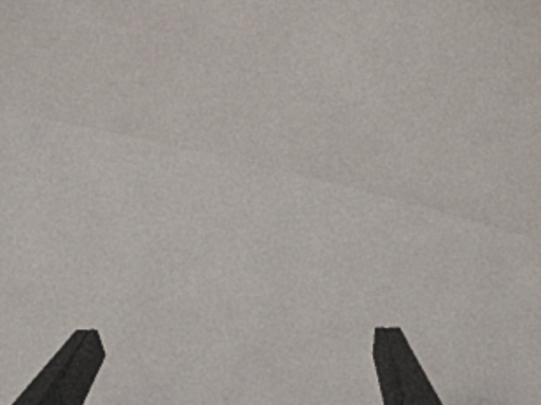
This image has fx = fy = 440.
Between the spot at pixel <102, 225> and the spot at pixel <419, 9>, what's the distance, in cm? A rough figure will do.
Around 21 cm.

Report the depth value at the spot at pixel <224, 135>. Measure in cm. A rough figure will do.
Around 22 cm.

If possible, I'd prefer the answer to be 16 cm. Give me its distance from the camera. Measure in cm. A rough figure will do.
Around 22 cm.

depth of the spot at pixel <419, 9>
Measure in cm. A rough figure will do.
Around 21 cm.

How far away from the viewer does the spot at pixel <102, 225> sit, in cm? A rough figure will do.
Around 23 cm.

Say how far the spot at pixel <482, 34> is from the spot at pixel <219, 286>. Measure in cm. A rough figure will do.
Around 20 cm.

